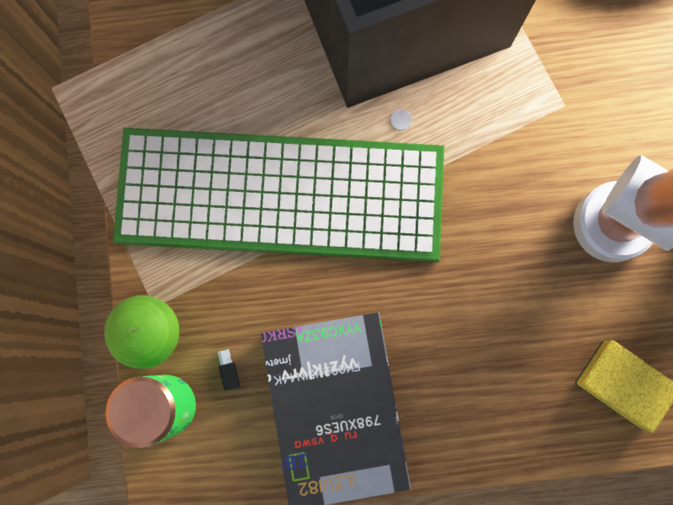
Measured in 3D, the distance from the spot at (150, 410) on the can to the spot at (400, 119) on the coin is 0.42 metres.
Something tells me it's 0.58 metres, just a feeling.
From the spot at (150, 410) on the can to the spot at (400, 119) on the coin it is 0.42 metres.
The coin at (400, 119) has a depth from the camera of 0.96 metres.
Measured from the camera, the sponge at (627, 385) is 0.88 metres away.
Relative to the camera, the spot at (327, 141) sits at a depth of 0.94 metres.
